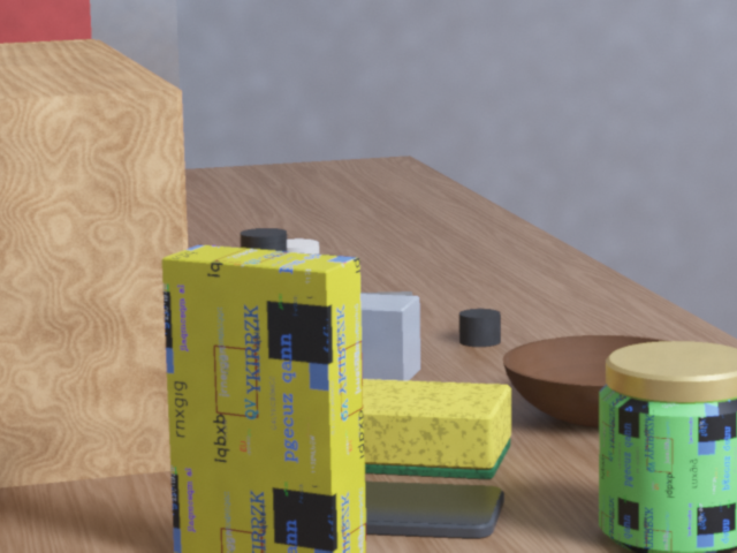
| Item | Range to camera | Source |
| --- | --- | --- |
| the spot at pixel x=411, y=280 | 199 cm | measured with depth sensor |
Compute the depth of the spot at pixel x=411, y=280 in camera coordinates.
199 cm.
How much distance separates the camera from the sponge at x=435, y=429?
137.6 cm.
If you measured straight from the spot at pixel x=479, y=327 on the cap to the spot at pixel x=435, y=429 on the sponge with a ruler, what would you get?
35.7 cm.
